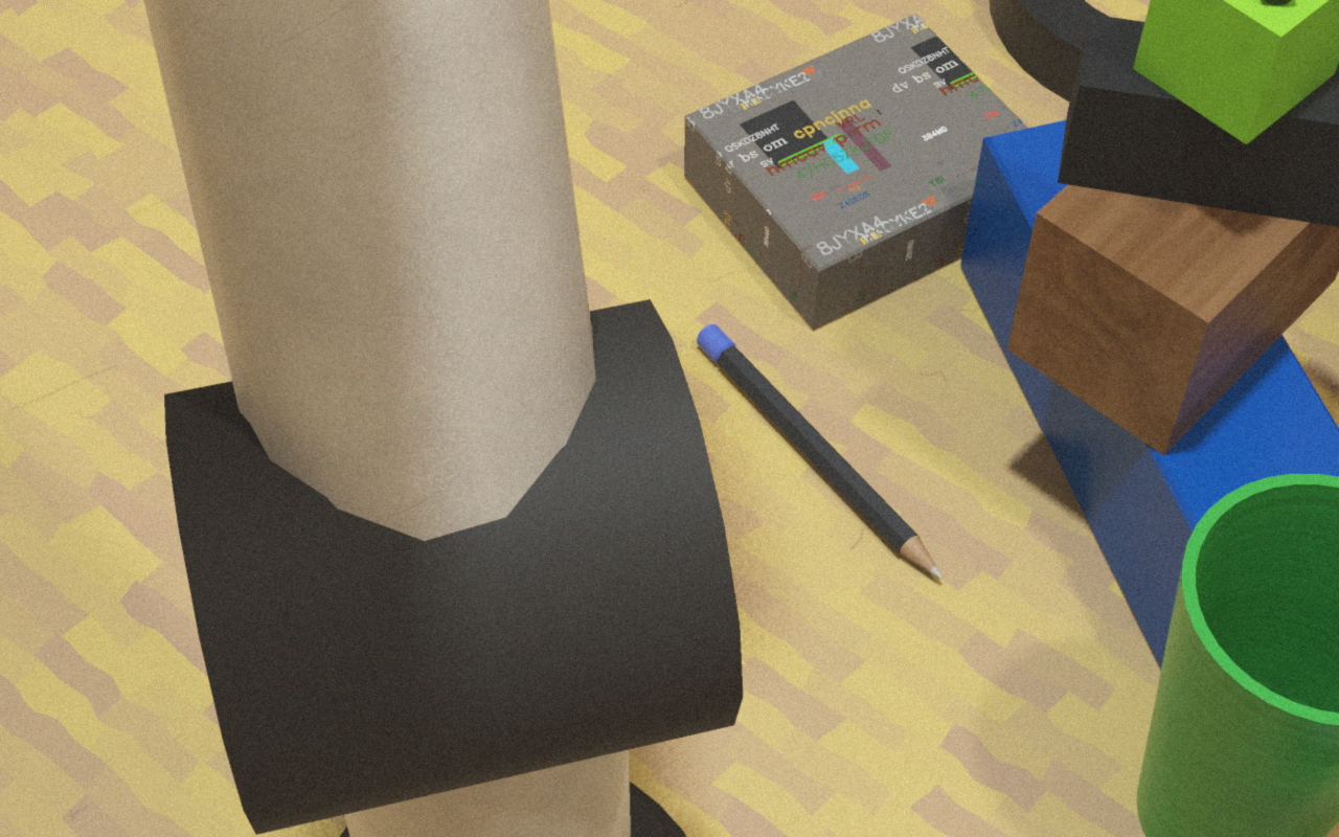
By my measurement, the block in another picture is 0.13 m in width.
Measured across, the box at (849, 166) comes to 0.09 m.
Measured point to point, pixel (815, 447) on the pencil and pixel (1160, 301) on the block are 0.13 m apart.
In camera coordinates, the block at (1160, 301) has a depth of 0.51 m.
